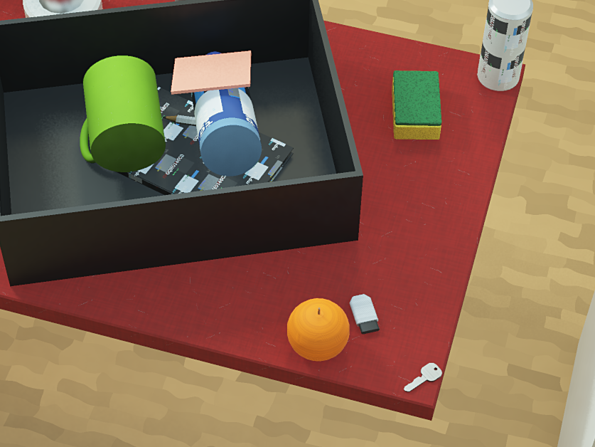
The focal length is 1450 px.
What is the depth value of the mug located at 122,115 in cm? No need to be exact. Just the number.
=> 165
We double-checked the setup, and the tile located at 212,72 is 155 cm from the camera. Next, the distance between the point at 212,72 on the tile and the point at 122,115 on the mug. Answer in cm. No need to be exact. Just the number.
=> 11
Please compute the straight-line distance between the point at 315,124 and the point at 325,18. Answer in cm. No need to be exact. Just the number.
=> 91
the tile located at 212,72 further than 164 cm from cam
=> nope
